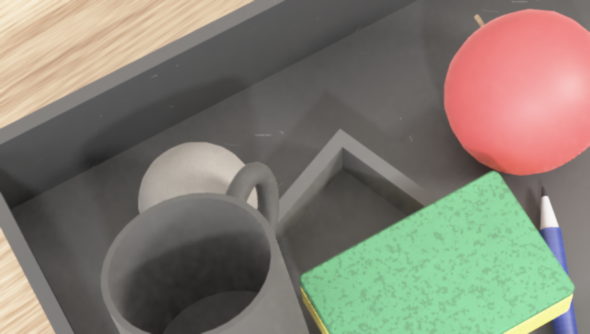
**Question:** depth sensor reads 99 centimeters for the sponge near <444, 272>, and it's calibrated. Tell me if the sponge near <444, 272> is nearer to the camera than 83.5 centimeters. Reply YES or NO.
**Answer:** NO

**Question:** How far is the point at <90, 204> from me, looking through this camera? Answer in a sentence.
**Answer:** That's 110.2 centimeters.

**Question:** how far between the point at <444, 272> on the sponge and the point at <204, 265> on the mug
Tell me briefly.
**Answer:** Straight line: 15 centimeters.

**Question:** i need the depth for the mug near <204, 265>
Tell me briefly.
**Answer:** 100 centimeters.

